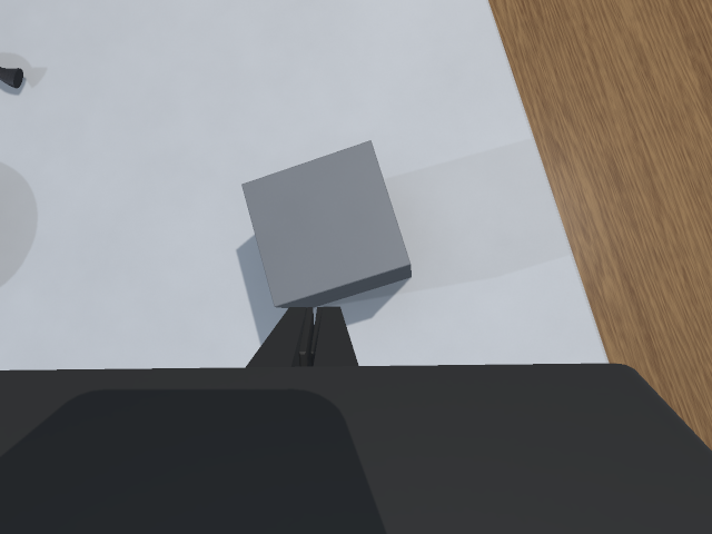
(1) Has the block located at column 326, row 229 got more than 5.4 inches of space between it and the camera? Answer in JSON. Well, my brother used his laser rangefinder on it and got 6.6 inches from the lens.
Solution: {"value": true}
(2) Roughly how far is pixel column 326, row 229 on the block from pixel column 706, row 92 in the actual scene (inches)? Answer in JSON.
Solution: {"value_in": 38.1}
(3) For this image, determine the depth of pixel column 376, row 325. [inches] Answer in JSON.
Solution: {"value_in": 8.3}
